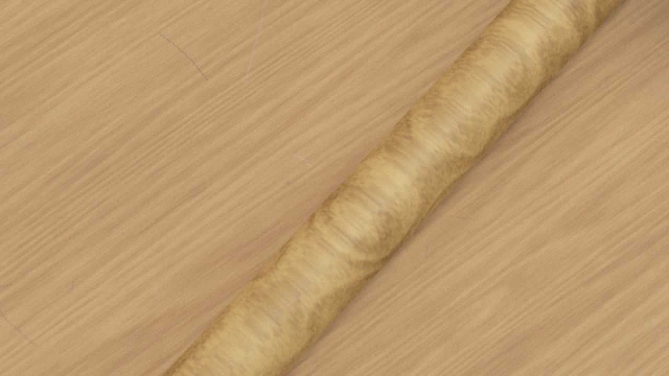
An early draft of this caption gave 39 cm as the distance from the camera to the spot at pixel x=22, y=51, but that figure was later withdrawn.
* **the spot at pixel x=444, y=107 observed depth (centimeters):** 36
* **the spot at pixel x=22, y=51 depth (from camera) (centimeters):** 40
